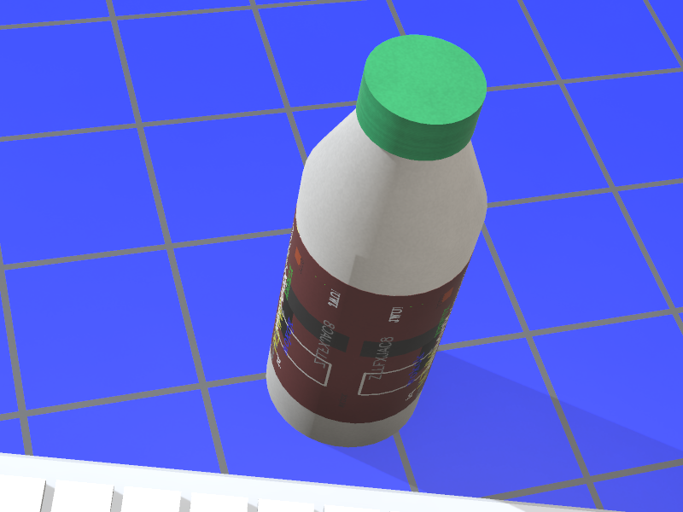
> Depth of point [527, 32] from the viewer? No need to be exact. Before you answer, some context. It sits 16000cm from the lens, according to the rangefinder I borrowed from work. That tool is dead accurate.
That 16000cm doesn't fit this picture. I'd estimate 54cm.
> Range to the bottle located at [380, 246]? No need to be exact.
34cm
